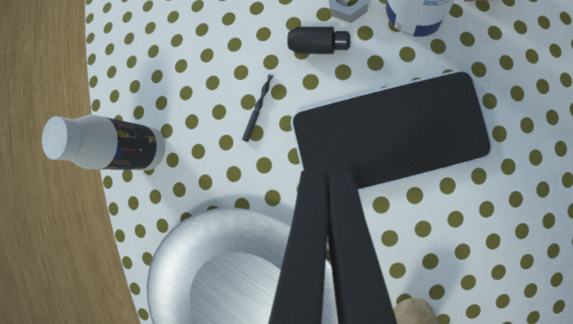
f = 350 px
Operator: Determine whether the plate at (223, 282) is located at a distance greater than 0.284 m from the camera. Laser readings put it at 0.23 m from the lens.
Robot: No.
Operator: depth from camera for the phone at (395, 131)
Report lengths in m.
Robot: About 0.204 m.
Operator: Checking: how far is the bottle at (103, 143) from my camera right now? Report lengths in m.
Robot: About 0.181 m.
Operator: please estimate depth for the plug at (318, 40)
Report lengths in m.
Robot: About 0.205 m.
